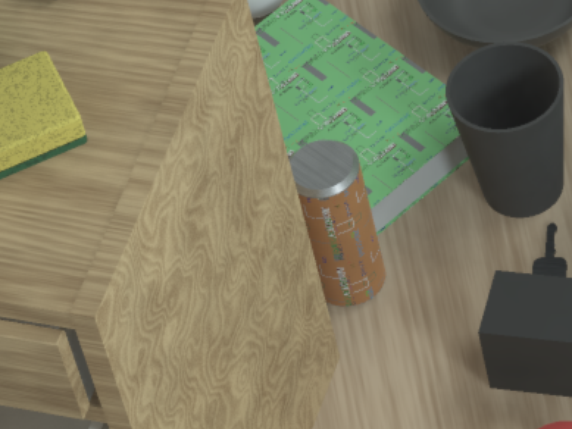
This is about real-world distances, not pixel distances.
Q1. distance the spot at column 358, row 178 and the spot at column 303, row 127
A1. Roughly 0.17 m.

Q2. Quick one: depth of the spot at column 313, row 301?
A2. Roughly 2.7 m.

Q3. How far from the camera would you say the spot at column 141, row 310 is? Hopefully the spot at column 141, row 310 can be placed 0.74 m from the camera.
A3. Roughly 2.38 m.

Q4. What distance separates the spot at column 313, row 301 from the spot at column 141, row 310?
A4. Roughly 0.33 m.

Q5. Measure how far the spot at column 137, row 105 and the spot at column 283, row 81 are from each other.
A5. Roughly 0.5 m.

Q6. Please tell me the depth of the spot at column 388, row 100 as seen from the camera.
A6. Roughly 2.88 m.

